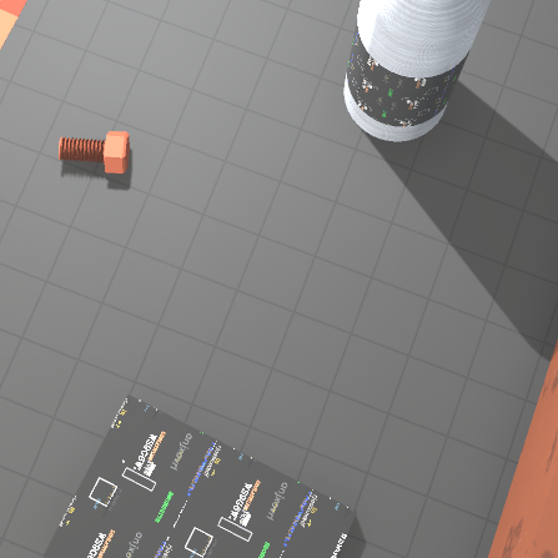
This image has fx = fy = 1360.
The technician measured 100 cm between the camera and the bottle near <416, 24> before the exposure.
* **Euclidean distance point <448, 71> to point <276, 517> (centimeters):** 40
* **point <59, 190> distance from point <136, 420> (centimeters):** 23
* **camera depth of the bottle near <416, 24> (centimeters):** 100
